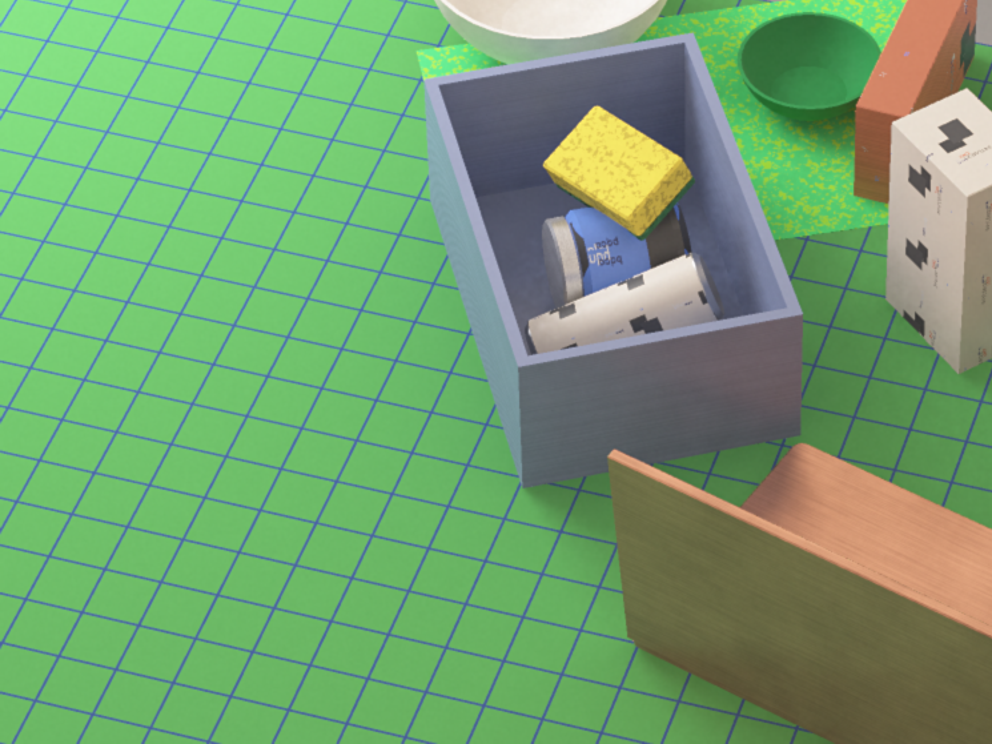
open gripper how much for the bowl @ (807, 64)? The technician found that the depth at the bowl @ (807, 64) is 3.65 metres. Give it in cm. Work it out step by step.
Distance = 365.0 cm (as stated)
Edge pixels: (748, 35), (862, 90)
Size in pixels = √((862 - 748)² + (90 - 35)²) = 127 px
Focal length ≈ 4950 px
Physical size = distance · size in pixels / focal length = 365.0 · 127 / 4950 = 9.4 cm
